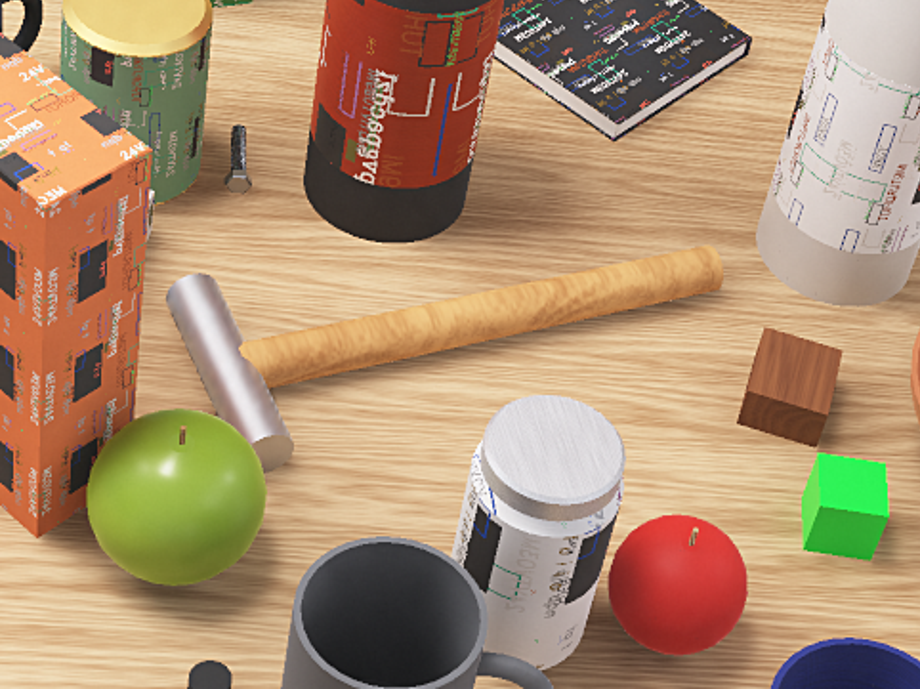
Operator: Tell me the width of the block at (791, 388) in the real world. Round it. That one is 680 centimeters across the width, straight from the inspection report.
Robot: I think there's been a mix-up: it looks like 4 centimeters, not 680 centimeters.
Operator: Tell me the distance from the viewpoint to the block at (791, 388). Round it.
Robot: 116 centimeters
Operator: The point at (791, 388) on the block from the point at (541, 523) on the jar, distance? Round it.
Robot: 24 centimeters
